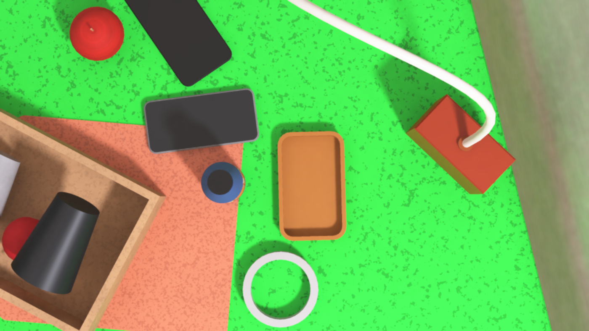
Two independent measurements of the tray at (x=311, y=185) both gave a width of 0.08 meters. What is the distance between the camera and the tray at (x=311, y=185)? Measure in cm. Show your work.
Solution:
Real size = 8.0 cm (your figure)
Opposite edges: (278, 186), (344, 185)
Size in the image = √((344 - 278)² + (186 - 185)²) = 66 px
Focal length ≈ 1180 px
Depth = focal length × real size / size in the image = 1180 × 8.0 / 66 = 143.0 cm
